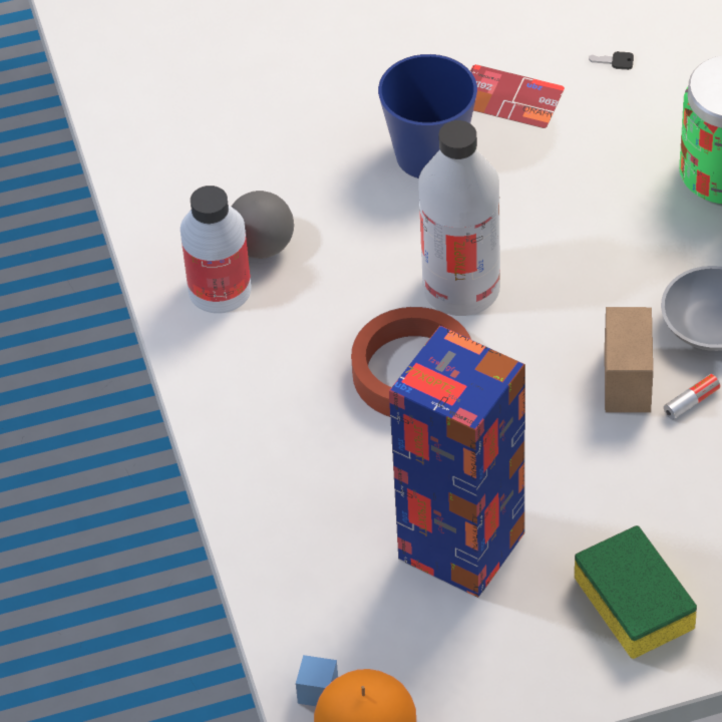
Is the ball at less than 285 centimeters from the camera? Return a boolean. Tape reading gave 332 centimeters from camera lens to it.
False
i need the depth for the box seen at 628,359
320 centimeters.
